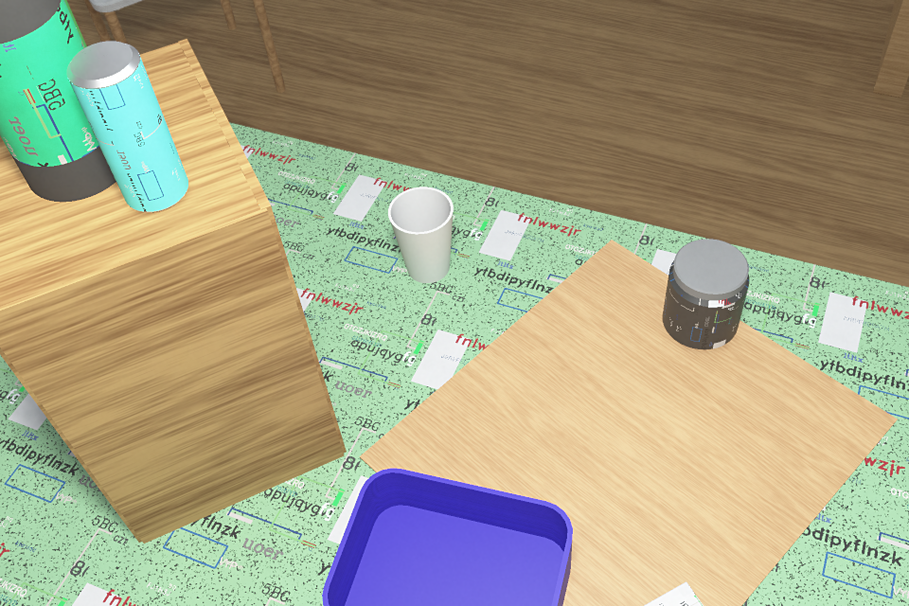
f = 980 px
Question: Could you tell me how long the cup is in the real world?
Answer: 117 millimetres.

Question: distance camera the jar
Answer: 1062 millimetres.

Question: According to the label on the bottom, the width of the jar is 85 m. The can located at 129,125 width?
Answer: 52 millimetres.

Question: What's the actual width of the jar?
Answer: 85 m can't be right. It looks like about 85 millimetres.

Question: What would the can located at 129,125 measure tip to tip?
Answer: 137 millimetres.

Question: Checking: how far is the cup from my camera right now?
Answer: 1172 millimetres.

